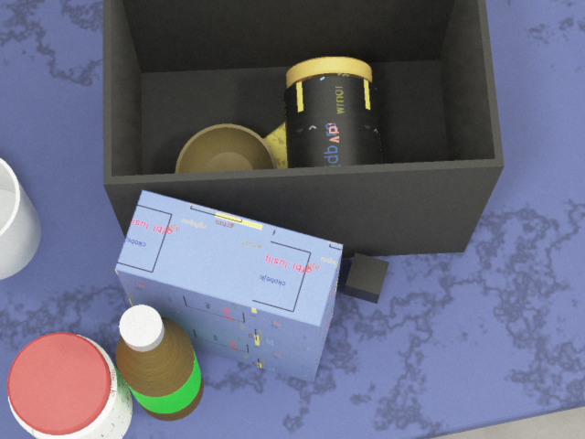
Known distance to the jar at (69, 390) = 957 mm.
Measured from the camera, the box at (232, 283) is 900 mm away.
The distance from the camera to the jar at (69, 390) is 957 mm.
